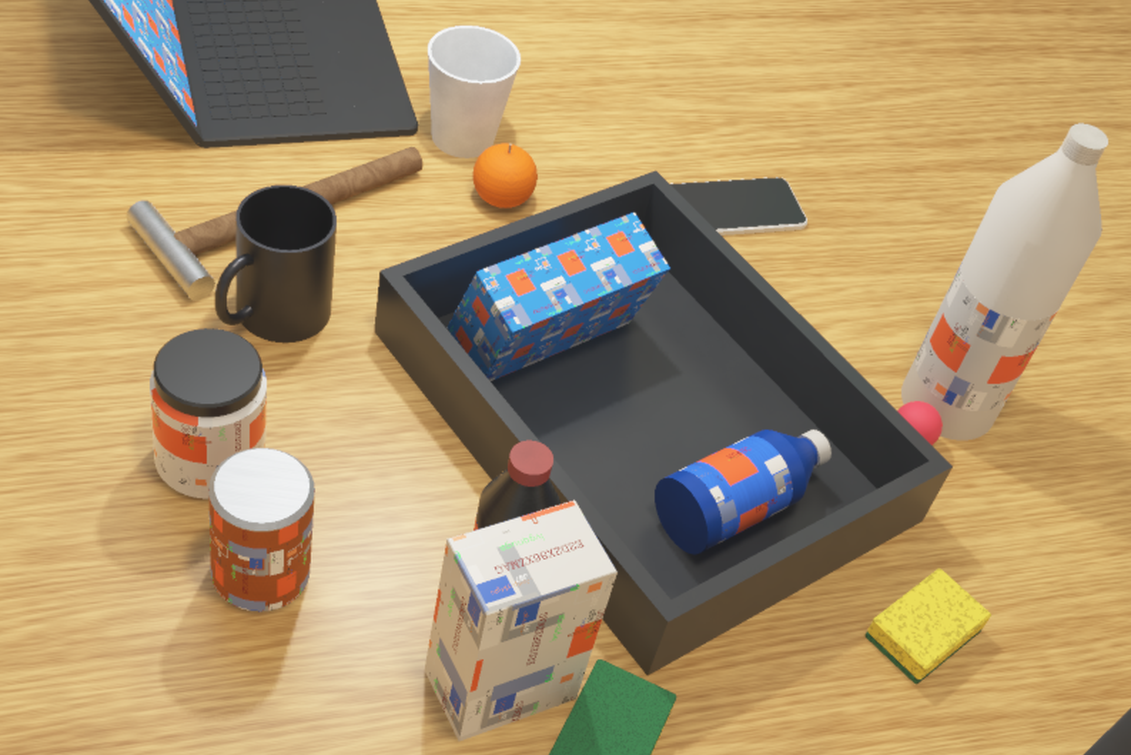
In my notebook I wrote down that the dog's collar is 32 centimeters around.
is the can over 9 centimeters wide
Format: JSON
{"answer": false}
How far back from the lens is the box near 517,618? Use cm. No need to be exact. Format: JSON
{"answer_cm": 100}
